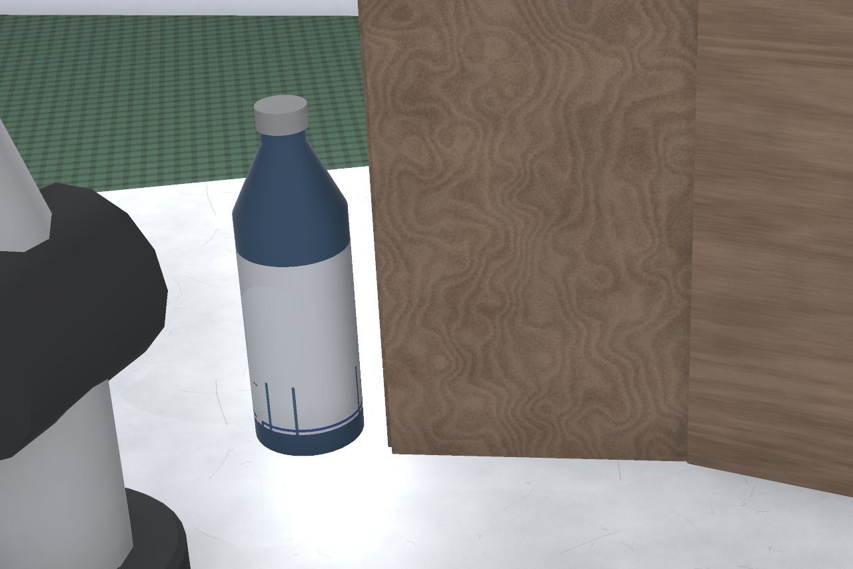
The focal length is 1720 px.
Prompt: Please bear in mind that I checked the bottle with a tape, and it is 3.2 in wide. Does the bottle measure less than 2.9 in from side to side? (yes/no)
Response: no

